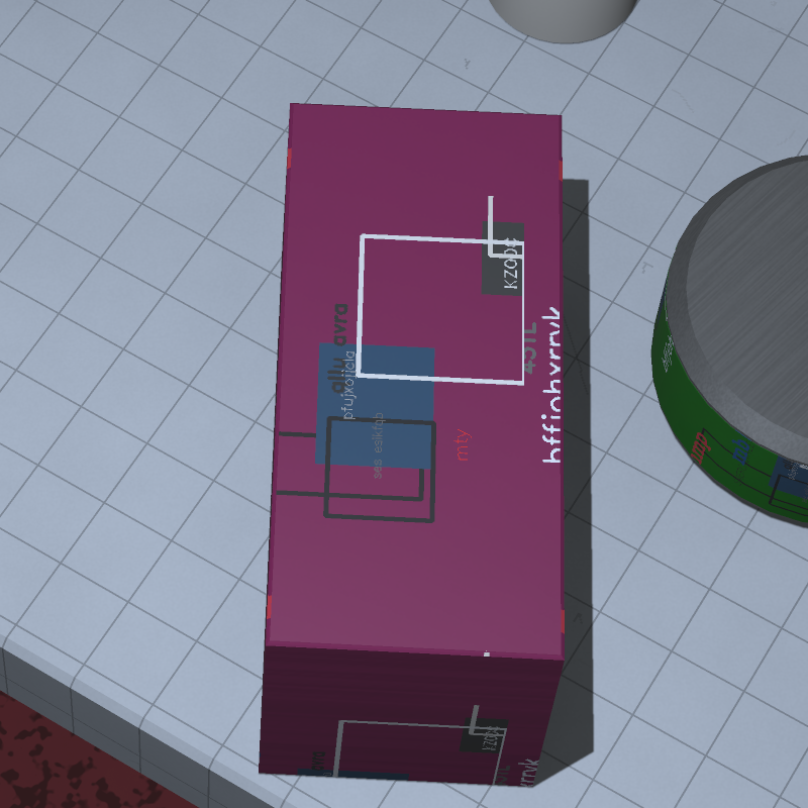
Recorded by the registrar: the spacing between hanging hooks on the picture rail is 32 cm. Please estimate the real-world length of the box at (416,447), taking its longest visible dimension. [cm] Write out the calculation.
Depth ≈ 70.5 cm
Opposite edges: (408, 780), (438, 109)
Span in the image = sqrt((438 - 408)^2 + (780 - 109)^2) = 672 px
Focal length ≈ 3210 px
Physical span = depth * span in the image / focal length = 70.5 * 672 / 3210 = 14.8 cm
